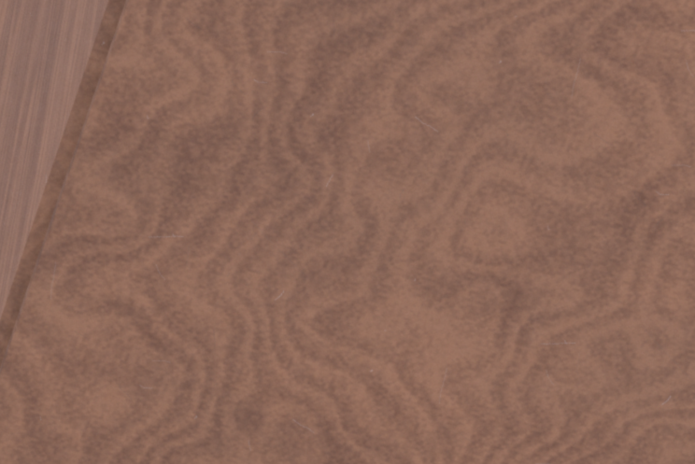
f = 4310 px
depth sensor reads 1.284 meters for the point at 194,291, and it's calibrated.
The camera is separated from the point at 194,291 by 1.284 meters.
